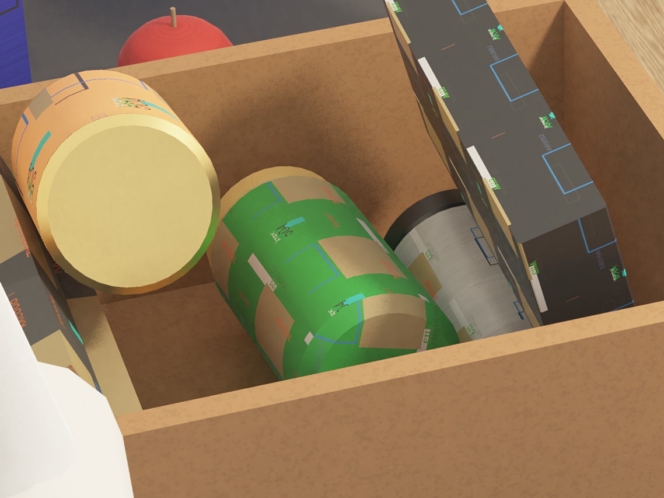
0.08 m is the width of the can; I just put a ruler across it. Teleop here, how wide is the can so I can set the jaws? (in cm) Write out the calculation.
Physical span ≈ 8.0 cm (your figure)
So the width is 8.0 cm.
